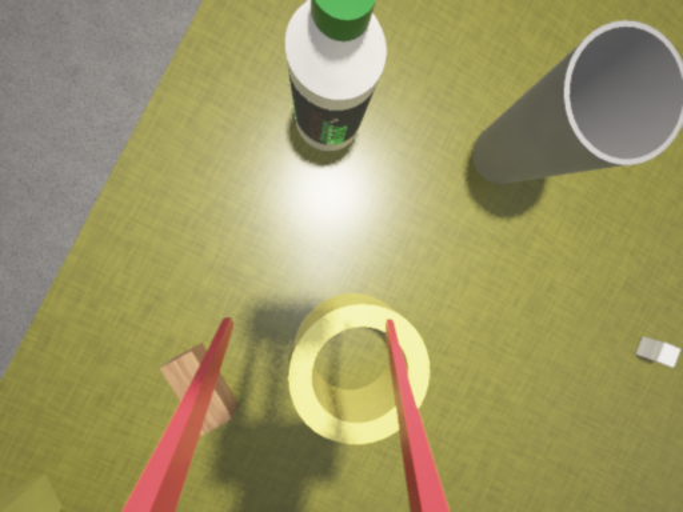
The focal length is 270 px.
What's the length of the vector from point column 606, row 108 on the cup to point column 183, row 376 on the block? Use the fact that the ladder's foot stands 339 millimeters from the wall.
380 millimeters
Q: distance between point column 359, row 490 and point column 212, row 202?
304 millimeters
